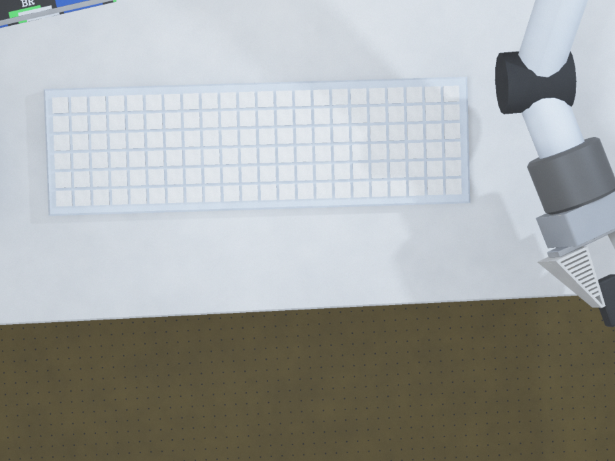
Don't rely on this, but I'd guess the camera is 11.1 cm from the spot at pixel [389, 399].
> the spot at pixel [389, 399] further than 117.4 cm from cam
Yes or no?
Yes
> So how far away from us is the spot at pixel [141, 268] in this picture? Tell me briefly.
Depth: 103.6 cm.
